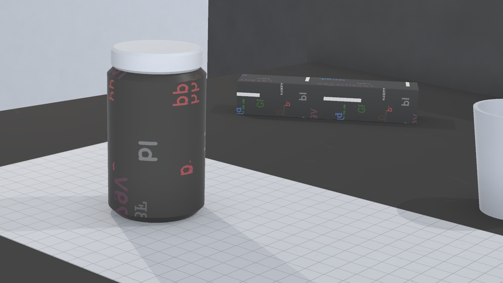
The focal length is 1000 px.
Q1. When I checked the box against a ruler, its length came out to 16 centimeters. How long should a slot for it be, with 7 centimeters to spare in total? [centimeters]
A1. 23 centimeters.

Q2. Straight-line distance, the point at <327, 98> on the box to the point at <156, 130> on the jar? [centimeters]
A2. Approximately 32.2 centimeters.

